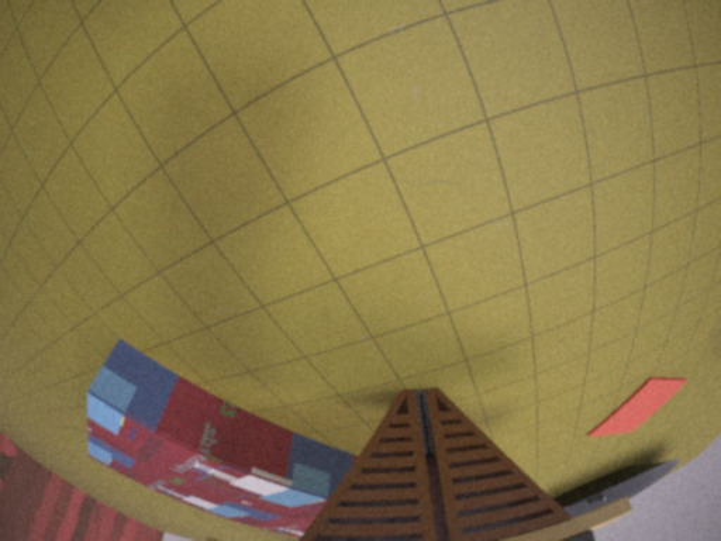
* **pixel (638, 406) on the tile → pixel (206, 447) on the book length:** 22 centimeters.
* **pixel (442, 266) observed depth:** 8.1 centimeters.
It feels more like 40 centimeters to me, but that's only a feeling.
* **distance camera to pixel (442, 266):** 8.1 centimeters.
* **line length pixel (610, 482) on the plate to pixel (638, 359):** 20.1 centimeters.
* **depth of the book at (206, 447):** 10.1 centimeters.
